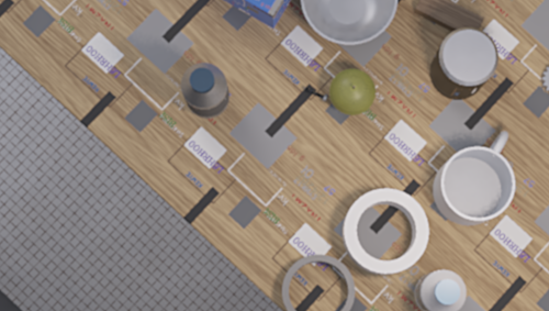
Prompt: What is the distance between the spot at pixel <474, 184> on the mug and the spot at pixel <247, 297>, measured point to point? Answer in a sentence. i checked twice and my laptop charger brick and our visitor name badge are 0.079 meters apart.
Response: I get 0.97 meters.

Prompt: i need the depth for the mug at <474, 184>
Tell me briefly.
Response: Around 1.59 meters.

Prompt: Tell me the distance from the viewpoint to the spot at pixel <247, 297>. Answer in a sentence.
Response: The spot at pixel <247, 297> sits about 2.48 meters away.

